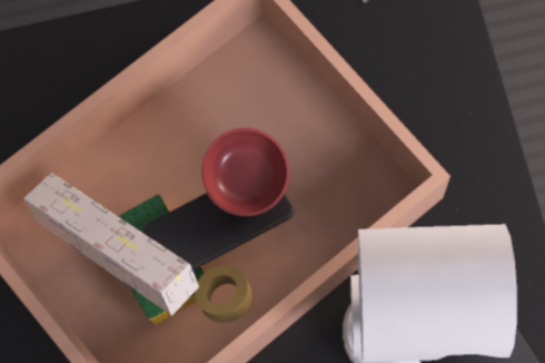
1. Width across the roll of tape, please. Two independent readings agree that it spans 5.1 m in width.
About 5.1 centimetres, going by the photo. Is 5.1 m a typo?
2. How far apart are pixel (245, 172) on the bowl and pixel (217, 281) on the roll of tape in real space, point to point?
11.4 centimetres
